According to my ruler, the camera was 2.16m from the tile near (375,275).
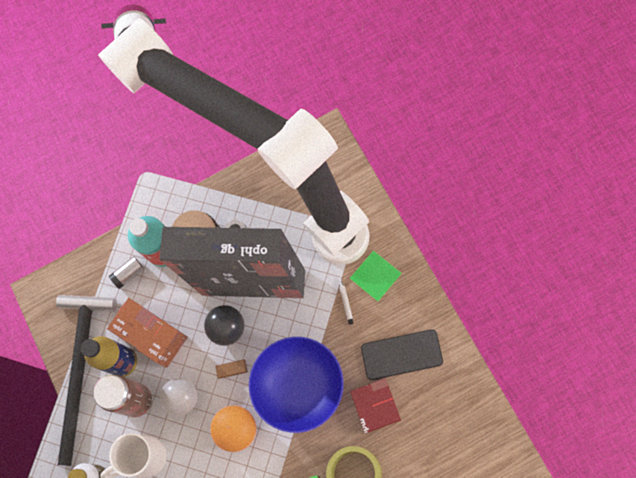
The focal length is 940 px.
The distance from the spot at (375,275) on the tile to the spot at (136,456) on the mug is 0.67m.
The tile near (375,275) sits 2.16m from the camera.
